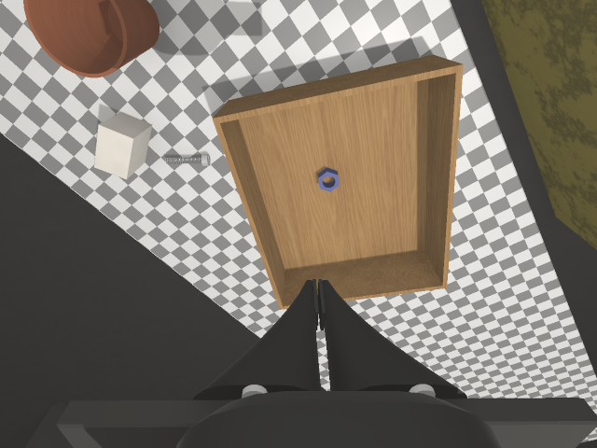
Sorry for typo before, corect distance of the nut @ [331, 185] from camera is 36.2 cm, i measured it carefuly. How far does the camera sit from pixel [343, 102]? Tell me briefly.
31.8 cm.

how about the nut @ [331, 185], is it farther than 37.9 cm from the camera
no

